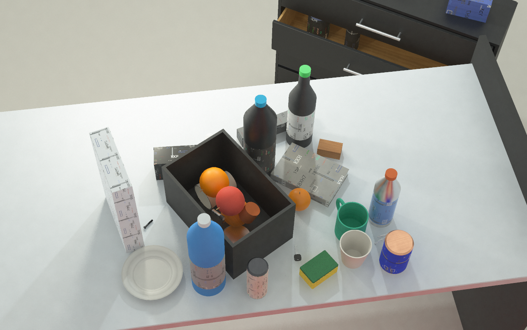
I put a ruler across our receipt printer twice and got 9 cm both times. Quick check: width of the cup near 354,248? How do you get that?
Distance: about 213.7 cm
Opposite edges: (340, 249), (371, 249)
Size in pixels = 371 - 340 = 31 px
Focal length: about 820 px
Real size = distance * size in pixels / focal length = 213.7 * 31 / 820 = 8.1 cm
